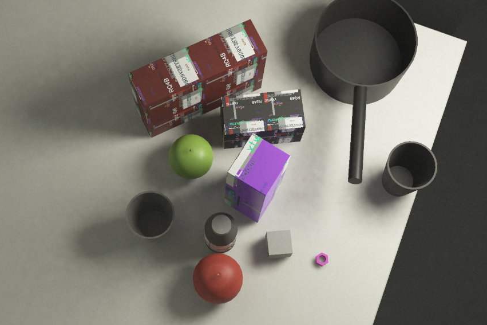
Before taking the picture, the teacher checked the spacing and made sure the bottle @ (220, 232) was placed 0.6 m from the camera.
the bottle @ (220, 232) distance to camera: 0.6 m
